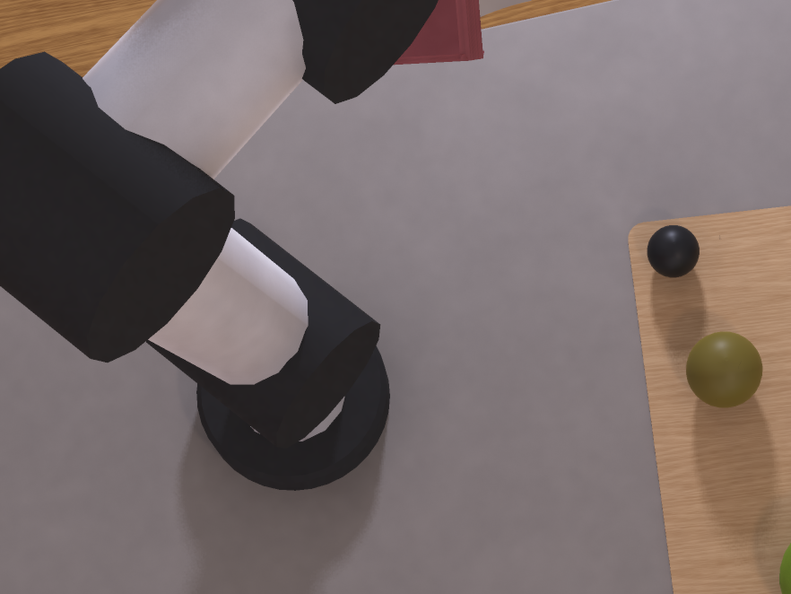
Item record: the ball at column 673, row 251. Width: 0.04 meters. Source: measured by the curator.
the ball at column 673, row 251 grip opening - 0.04 meters.
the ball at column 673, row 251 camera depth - 1.72 meters.
